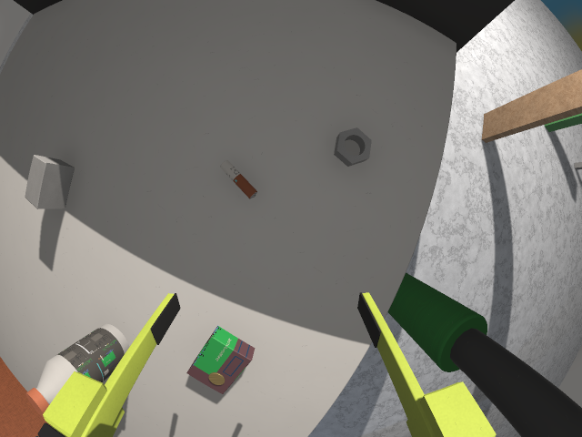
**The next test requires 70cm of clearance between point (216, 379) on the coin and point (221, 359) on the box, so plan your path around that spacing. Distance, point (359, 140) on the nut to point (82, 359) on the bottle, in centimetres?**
About 38.3cm, straight-line.

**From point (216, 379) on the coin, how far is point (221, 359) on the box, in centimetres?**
Estimated: 3cm.

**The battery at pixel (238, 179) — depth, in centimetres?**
Roughly 21.7cm from the viewpoint.

